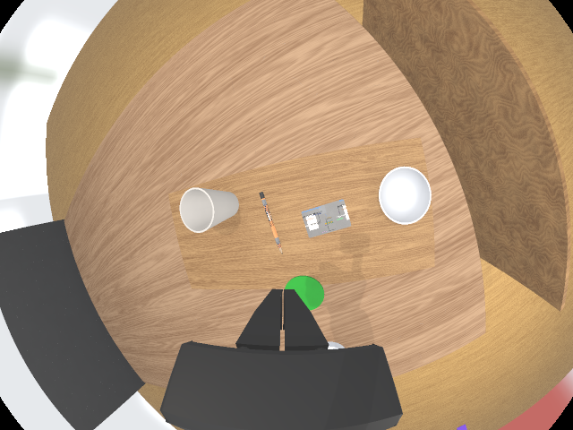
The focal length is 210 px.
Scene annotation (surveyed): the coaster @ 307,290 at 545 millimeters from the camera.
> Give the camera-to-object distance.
545 millimeters.
